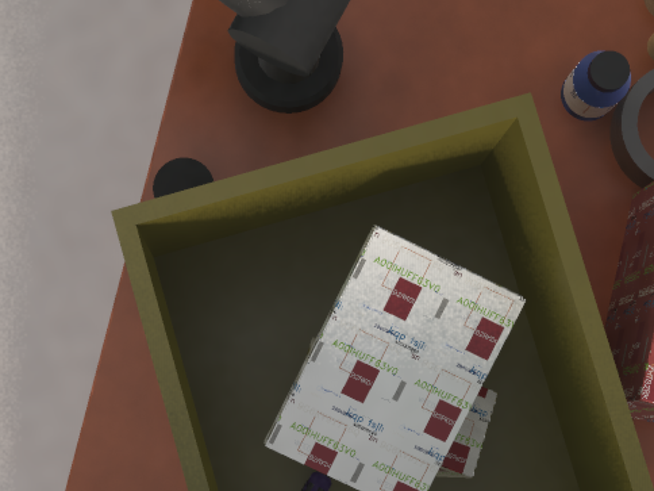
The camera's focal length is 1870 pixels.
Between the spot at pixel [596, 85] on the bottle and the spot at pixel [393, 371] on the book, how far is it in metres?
~0.27 meters.
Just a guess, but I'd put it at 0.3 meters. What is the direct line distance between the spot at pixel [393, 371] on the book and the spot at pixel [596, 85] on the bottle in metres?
~0.27 meters.
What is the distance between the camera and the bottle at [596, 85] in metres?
~1.43 meters.
